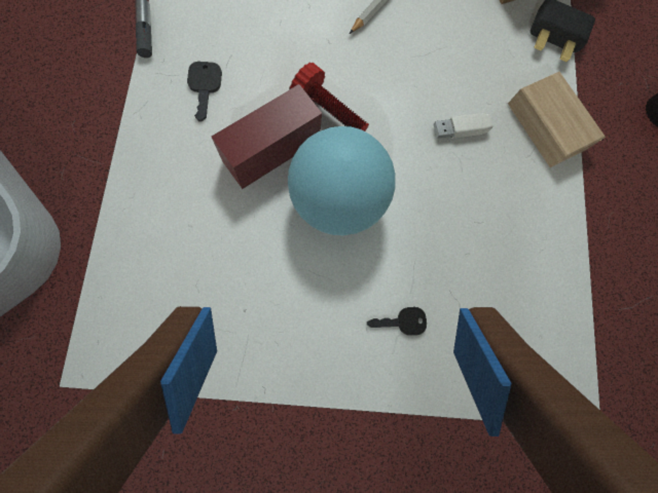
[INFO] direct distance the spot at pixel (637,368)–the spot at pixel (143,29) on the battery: 42.1 centimetres.
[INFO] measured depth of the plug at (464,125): 28.5 centimetres.
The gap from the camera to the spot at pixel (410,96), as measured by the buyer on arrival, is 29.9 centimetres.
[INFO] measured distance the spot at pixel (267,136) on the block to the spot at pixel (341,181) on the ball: 6.6 centimetres.
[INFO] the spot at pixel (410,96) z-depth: 29.9 centimetres.
